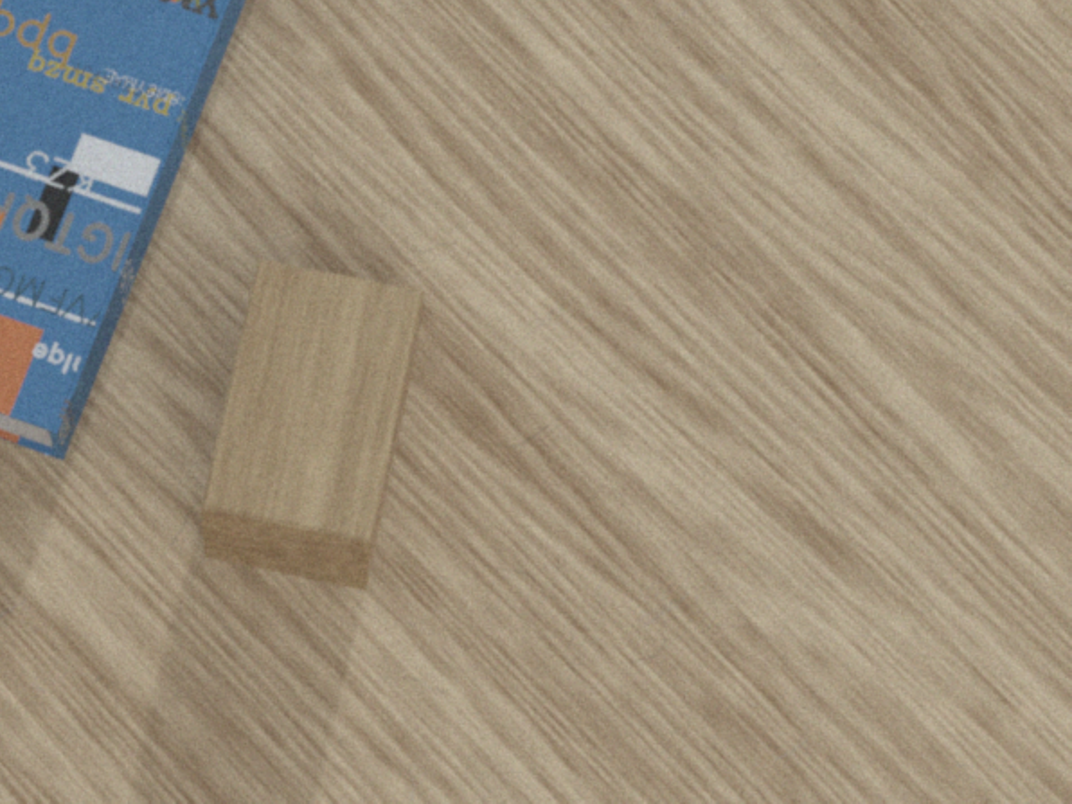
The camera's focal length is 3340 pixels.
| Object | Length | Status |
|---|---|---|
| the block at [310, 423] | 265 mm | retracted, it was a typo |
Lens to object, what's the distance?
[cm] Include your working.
Real size: about 7.2 cm
Opposite edges: (278, 570), (341, 275)
Size in pixels = sqrt((341 - 278)^2 + (570 - 275)^2) = 302 px
Depth = focal length * real size / size in pixels = 3340 * 7.2 / 302 = 79.6 cm
